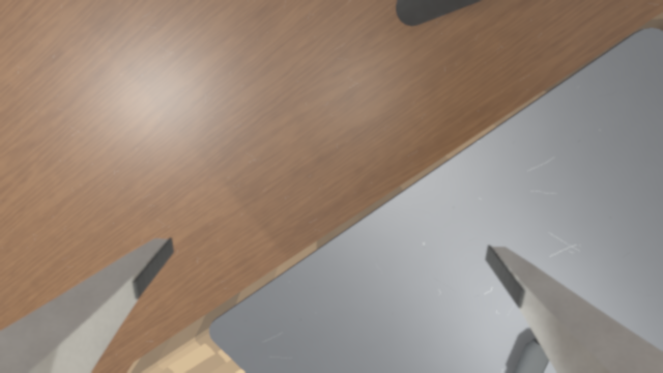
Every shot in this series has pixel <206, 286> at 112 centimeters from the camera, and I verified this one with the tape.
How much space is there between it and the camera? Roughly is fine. 112 centimeters
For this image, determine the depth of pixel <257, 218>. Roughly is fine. 105 centimeters
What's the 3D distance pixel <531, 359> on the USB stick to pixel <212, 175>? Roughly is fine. 91 centimeters
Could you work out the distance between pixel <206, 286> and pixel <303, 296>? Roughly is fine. 100 centimeters
